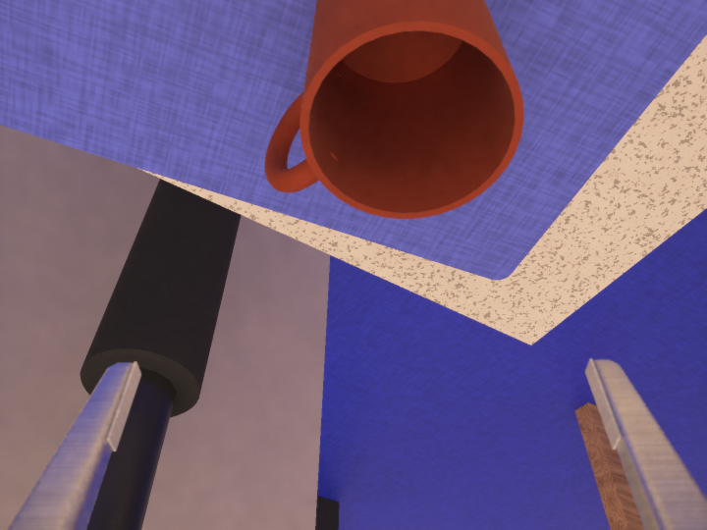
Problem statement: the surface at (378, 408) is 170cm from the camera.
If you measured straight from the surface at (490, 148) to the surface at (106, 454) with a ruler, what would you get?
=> 16.8cm
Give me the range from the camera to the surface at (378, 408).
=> 170cm
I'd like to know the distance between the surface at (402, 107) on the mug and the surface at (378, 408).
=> 148.6cm
